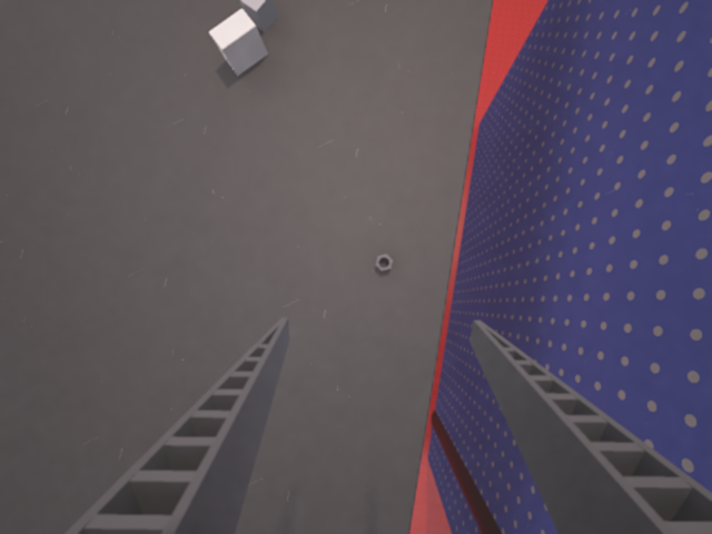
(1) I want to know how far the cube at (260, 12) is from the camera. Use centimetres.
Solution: Roughly 40.9 cm
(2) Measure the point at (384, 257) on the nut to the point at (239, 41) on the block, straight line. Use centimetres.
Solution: Roughly 33.5 cm
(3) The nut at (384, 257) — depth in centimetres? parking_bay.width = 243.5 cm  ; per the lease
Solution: Roughly 37.1 cm
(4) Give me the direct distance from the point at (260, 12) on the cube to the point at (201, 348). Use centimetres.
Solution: Roughly 45.5 cm
